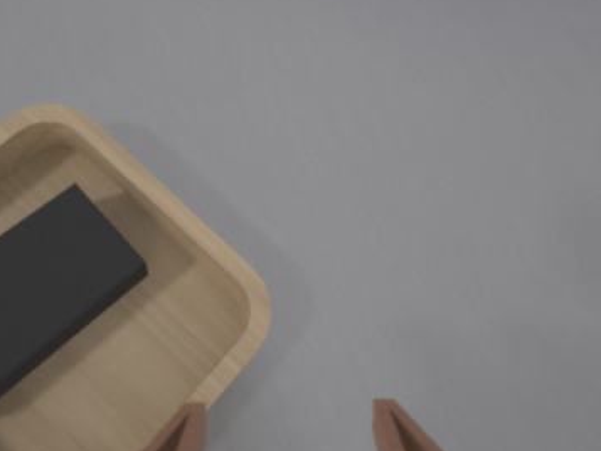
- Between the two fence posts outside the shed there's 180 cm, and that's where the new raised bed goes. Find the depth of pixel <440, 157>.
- 24.2 cm
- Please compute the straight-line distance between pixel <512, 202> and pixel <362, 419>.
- 11.8 cm
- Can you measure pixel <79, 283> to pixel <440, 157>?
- 16.1 cm
